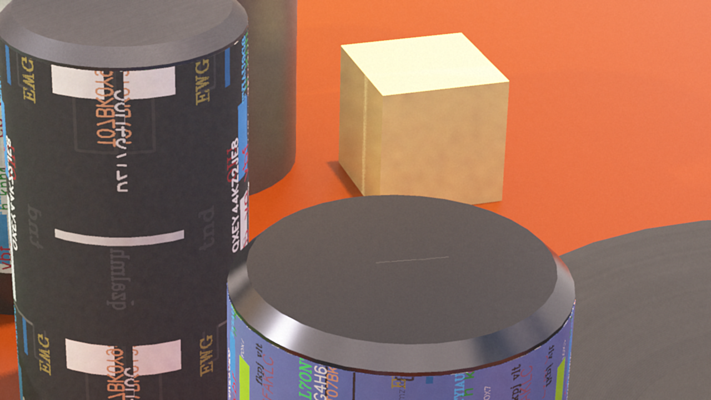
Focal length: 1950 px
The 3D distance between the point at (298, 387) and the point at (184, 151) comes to 4.9 inches.
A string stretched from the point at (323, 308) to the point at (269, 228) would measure 1.4 inches.
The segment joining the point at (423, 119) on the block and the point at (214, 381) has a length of 6.2 inches.
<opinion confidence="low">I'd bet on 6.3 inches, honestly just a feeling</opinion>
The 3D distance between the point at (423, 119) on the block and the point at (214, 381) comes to 6.2 inches.
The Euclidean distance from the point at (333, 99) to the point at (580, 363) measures 8.8 inches.
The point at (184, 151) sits 19.7 inches from the camera.
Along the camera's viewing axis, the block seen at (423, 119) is 26 inches out.
